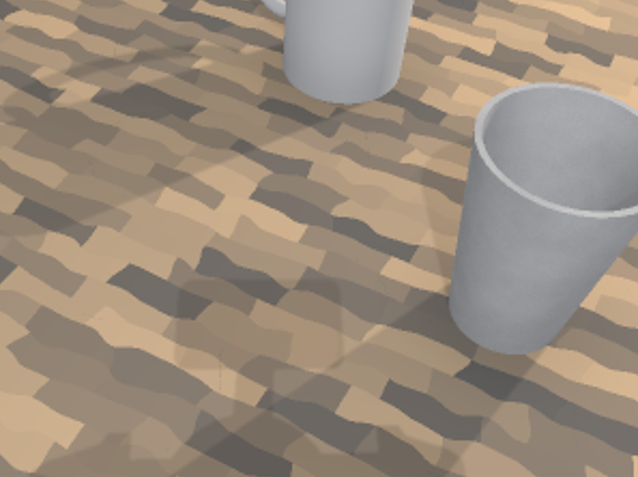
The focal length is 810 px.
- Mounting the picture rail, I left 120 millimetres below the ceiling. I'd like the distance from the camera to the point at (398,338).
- About 383 millimetres.
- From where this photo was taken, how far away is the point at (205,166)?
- Looks like 450 millimetres.
